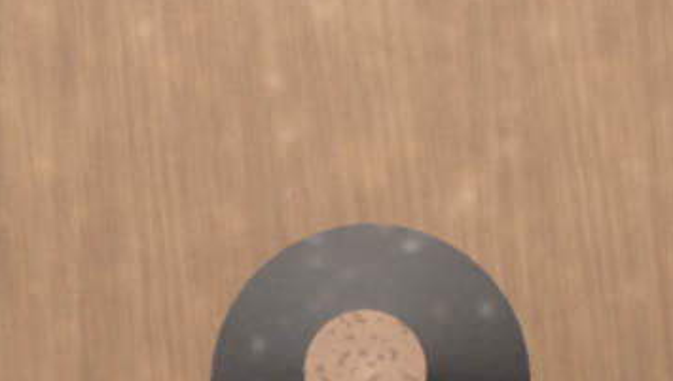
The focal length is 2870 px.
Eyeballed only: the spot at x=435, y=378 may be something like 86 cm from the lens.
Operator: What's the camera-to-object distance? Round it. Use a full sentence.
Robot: The camera sees the spot at x=435, y=378 at a depth of 74 cm.
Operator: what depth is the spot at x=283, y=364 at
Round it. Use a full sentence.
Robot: The camera is separated from the spot at x=283, y=364 by 75 cm.
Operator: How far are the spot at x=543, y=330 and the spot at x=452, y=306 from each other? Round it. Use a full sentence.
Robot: The Euclidean distance from the spot at x=543, y=330 to the spot at x=452, y=306 measures 26 cm.
